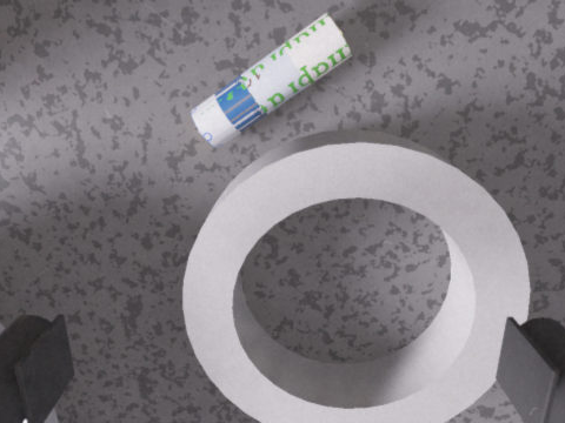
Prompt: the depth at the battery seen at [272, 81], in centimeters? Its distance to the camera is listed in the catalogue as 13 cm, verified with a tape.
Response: That's 13 cm.

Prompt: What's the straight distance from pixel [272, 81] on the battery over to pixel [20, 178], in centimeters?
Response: It comes to 9.5 cm.

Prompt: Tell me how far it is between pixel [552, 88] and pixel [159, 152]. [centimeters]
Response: 12.5 cm

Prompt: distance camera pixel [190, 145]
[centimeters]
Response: Depth: 15.1 cm.

